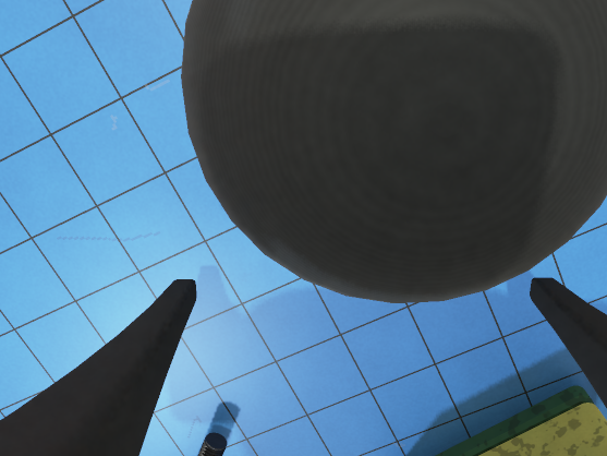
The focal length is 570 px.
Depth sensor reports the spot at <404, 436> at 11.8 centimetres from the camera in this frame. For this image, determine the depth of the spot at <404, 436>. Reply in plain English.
That's given as 11.8 centimetres.
